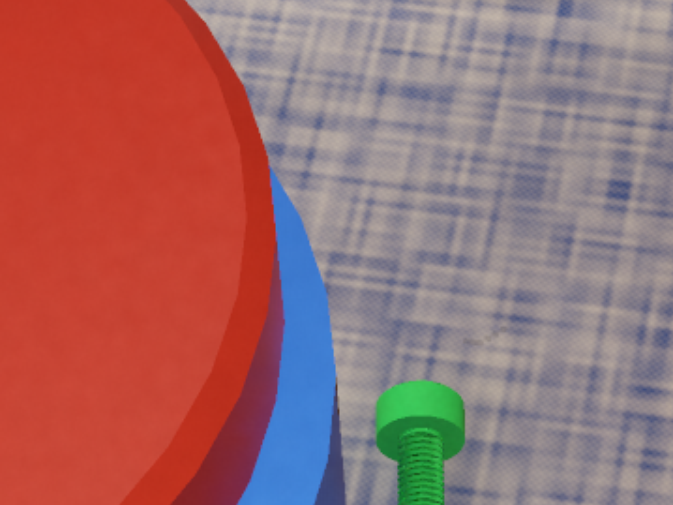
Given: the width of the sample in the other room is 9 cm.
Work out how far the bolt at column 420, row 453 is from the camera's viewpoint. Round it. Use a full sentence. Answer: The bolt at column 420, row 453 has a depth from the camera of 36 cm.
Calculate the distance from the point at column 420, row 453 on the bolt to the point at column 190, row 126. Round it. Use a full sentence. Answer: The segment joining the point at column 420, row 453 on the bolt and the point at column 190, row 126 has a length of 11 cm.
